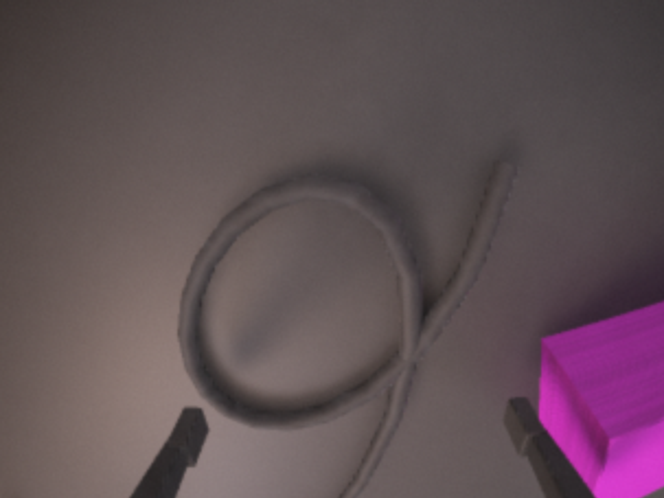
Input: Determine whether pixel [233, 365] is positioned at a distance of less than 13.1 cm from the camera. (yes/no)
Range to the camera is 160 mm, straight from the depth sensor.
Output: no
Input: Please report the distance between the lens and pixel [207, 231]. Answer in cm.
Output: 14
